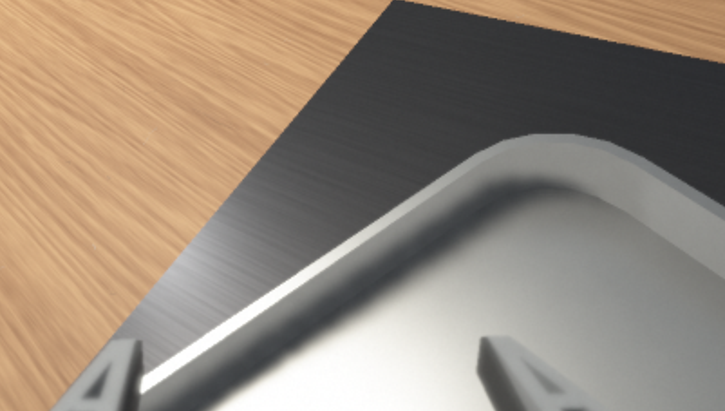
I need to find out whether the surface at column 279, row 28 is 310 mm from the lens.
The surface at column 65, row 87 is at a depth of 353 mm.
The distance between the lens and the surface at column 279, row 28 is 358 mm.
